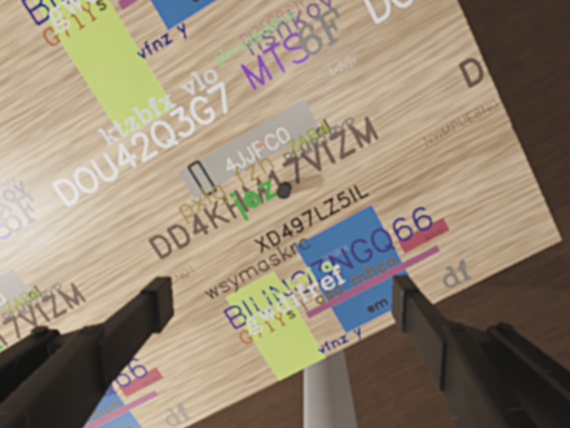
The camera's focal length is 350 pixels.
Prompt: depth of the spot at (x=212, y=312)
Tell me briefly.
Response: I'd say 43.8 centimeters.

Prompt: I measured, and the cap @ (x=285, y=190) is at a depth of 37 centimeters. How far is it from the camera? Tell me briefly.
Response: Depth: 37 centimeters.

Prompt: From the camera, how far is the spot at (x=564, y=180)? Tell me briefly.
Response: 125.9 centimeters from the camera.

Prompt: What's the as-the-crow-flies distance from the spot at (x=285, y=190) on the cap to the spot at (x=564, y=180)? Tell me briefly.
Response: Straight line: 137.7 centimeters.

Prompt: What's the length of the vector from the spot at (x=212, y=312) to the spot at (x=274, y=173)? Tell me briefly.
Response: Straight line: 18.6 centimeters.

